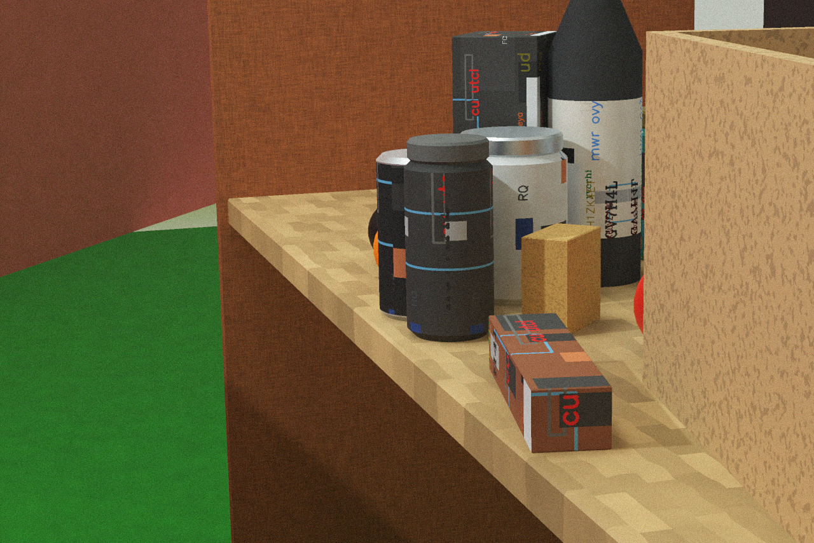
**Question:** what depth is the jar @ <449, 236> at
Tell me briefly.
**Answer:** The jar @ <449, 236> sits about 110.1 centimetres away.

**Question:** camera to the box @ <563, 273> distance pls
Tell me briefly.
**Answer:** The camera is 112.2 centimetres from the box @ <563, 273>.

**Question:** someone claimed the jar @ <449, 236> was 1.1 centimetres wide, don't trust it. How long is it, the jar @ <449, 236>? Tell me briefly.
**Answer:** Around 14.5 centimetres long.

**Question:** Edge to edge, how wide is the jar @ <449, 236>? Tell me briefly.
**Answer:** Looks like 6.1 centimetres.

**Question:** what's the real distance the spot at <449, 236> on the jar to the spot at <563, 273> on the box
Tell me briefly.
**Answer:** My estimate is 8.7 centimetres.

